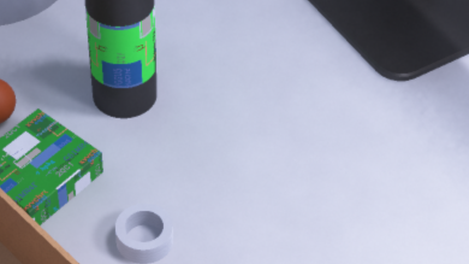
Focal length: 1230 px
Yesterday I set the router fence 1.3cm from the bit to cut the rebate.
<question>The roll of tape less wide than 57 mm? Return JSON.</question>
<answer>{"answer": true}</answer>
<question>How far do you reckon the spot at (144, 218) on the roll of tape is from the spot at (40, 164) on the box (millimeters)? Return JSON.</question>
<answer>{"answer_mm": 101}</answer>
